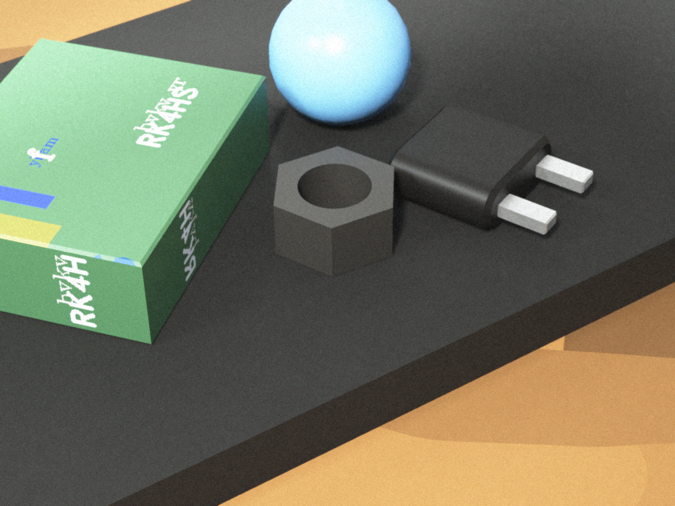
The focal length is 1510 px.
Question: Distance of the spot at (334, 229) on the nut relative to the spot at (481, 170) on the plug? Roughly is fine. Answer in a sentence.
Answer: I get 5 cm.

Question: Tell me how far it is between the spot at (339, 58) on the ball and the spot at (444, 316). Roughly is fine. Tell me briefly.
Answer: roughly 9 cm

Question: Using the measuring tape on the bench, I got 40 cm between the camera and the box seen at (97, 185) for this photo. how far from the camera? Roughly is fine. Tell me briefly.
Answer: 40 cm from the camera.

